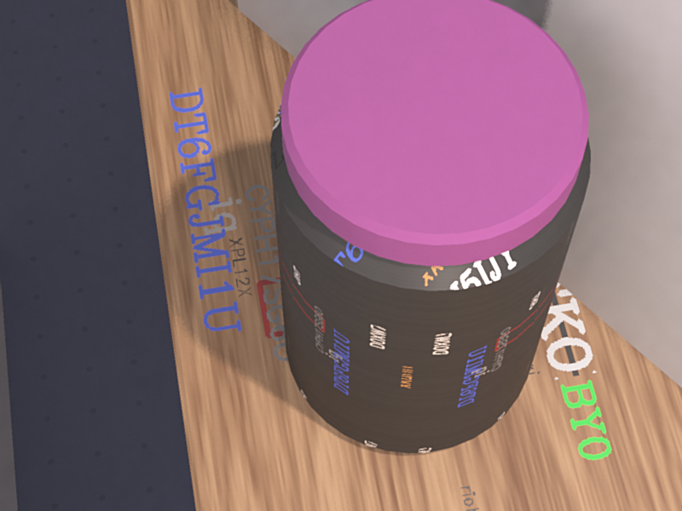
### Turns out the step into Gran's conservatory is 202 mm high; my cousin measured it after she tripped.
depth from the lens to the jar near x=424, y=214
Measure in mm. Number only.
334

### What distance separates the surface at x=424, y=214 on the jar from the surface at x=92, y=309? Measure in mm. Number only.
988

